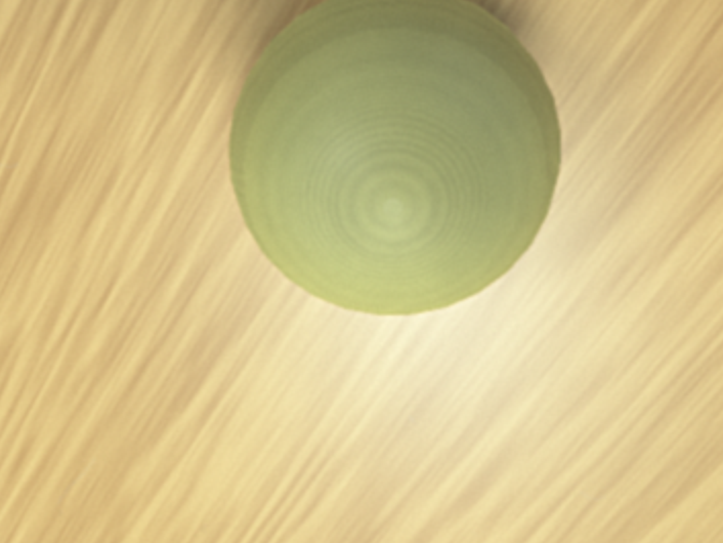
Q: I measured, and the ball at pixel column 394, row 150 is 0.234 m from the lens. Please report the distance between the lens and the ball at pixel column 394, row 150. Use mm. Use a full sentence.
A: The depth of the ball at pixel column 394, row 150 is 234 millimeters.
